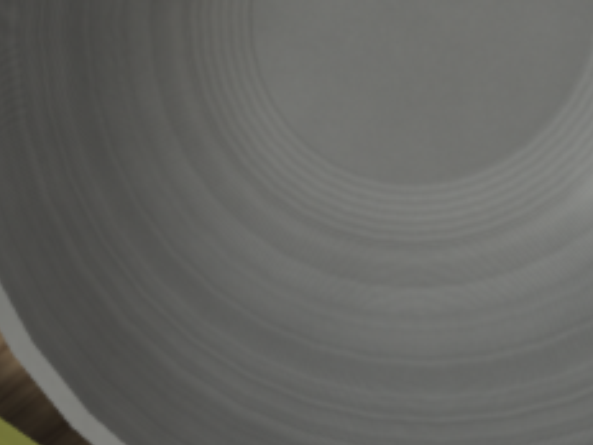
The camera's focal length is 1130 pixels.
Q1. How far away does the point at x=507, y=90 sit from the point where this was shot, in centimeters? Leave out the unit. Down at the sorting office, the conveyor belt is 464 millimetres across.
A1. 19.6

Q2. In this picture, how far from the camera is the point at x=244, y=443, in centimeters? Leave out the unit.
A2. 16.7

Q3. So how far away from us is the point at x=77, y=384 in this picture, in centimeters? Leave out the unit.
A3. 14.7

